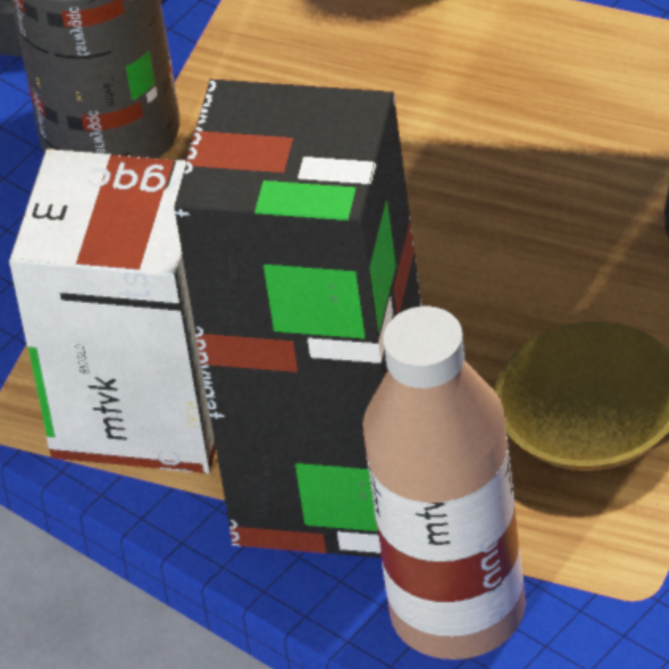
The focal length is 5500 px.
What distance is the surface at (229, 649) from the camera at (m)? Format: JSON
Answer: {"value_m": 3.04}
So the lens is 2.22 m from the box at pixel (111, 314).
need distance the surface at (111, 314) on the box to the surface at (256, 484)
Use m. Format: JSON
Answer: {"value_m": 0.09}
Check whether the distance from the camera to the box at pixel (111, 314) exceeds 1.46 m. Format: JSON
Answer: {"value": true}
